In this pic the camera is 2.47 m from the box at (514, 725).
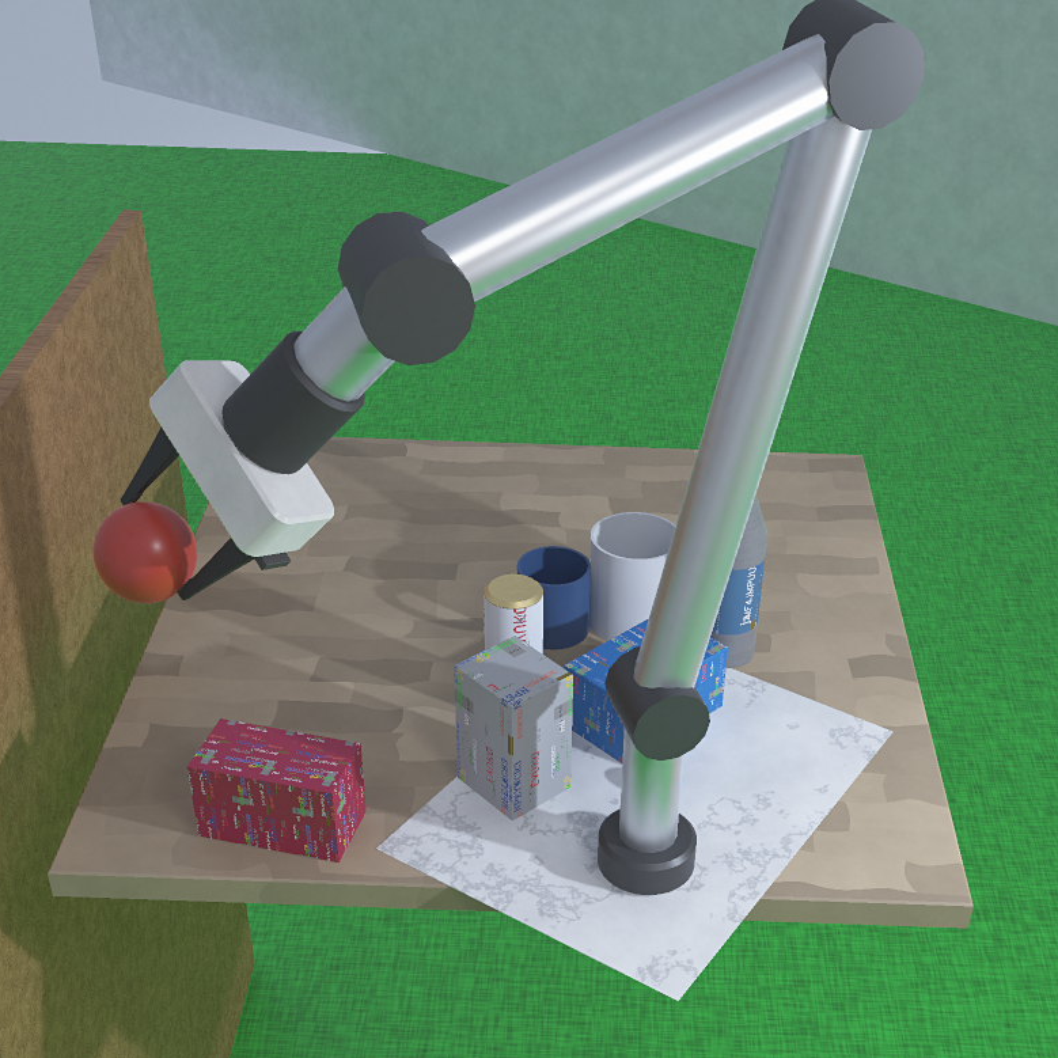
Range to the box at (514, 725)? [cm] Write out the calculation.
Distance from the camera ≈ 247.0 cm, as given
So the depth is 247.0 cm.
